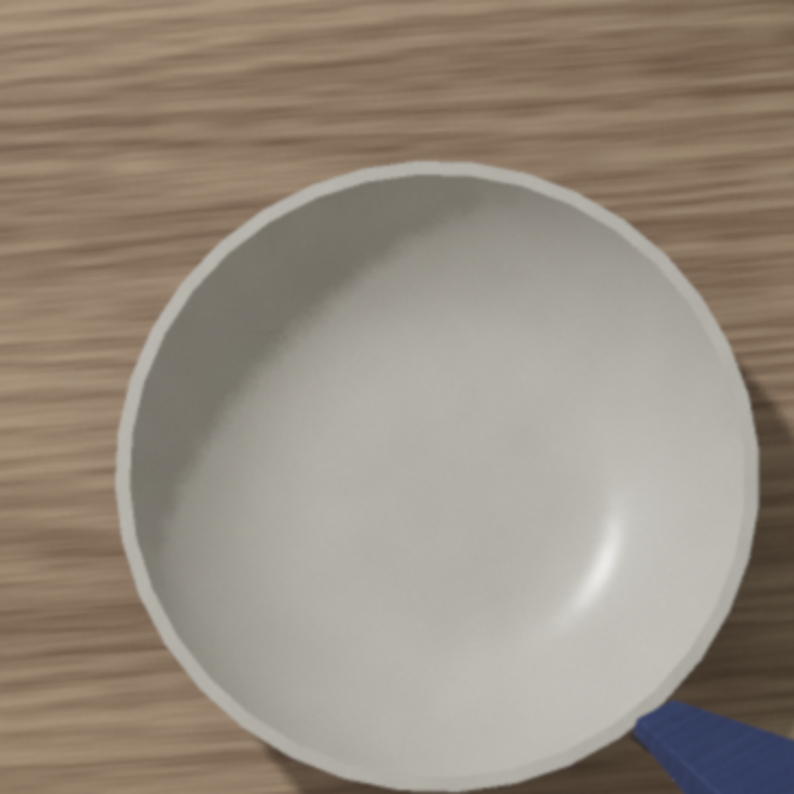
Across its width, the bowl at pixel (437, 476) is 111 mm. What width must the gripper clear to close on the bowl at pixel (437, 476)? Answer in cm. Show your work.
True size: about 11.1 cm (as stated)
No estimate is needed, so the answer is 11.1 cm.
